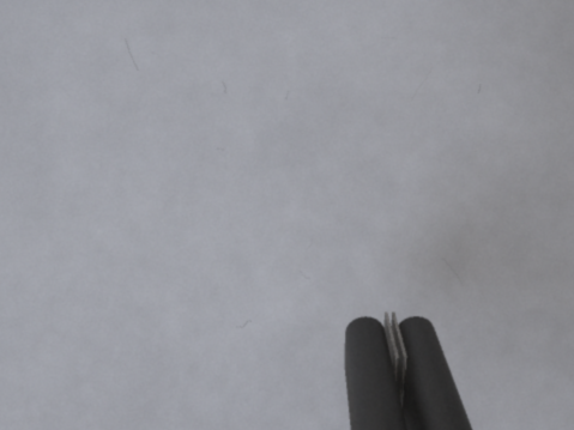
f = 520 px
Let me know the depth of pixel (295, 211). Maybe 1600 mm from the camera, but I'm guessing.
169 mm

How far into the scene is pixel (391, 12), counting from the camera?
179 mm

